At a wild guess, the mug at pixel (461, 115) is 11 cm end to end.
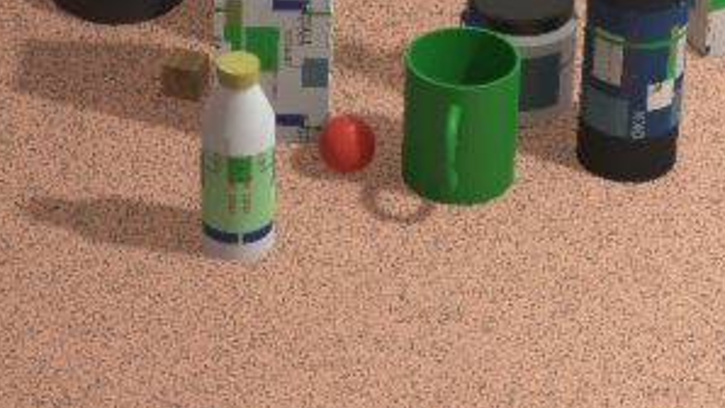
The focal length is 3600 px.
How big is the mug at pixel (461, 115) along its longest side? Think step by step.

Distance ≈ 266.7 cm
Edges: (457, 205), (464, 28)
Apparent span = √((464 - 457)² + (205 - 28)²) = 177 px
True span = distance × apparent span / focal length = 266.7 × 177 / 3600 = 13.1 cm
